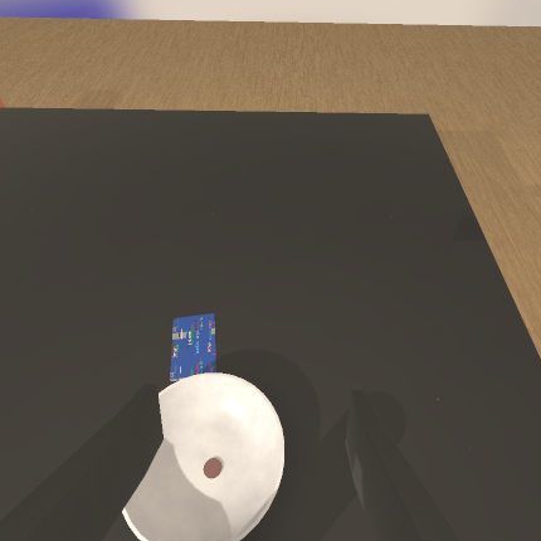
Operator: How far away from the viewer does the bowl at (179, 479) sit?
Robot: That's 29.9 centimetres.
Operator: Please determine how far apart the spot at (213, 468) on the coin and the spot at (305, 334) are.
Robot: Just about 18.1 centimetres.
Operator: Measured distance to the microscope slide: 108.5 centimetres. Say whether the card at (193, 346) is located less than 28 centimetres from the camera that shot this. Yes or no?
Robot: no
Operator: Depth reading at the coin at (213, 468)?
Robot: Roughly 30.2 centimetres.
